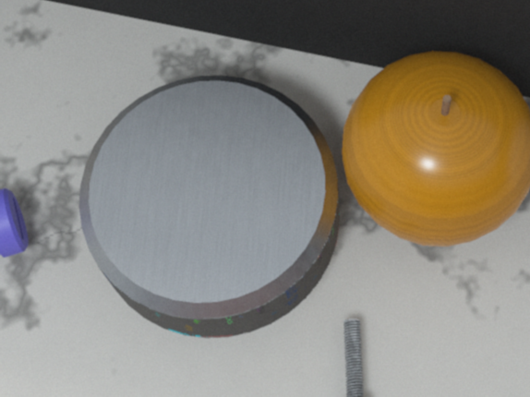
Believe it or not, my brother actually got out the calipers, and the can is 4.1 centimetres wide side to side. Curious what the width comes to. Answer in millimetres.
41 millimeters
